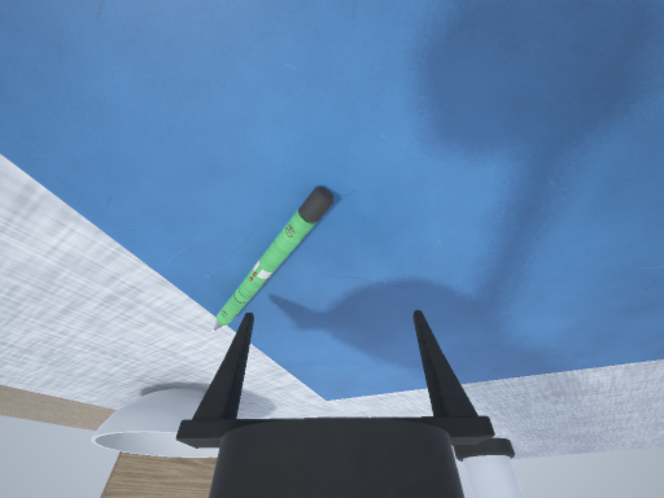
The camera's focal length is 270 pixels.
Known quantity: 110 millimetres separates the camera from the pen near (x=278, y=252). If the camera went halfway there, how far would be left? 55 millimetres.
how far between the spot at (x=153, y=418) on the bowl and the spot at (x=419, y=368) 208 millimetres.
